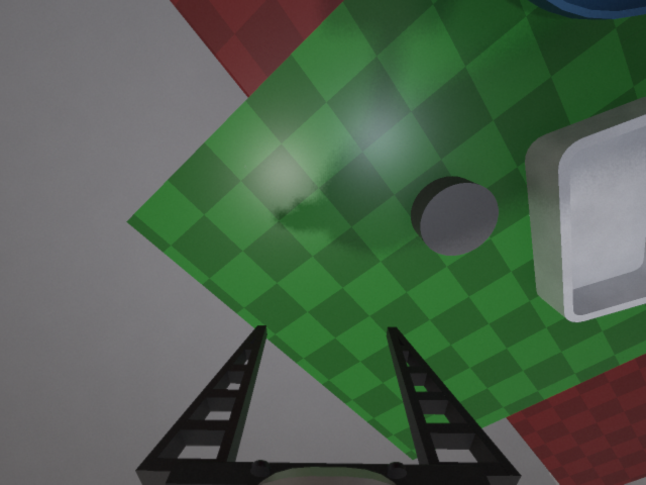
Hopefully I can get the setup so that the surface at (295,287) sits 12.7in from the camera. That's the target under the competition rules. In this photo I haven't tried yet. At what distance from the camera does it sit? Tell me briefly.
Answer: The depth of the surface at (295,287) is 10in.
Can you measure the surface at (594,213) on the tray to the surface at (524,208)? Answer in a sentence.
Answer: A straight line from the surface at (594,213) on the tray to the surface at (524,208) would be 2.2in long.
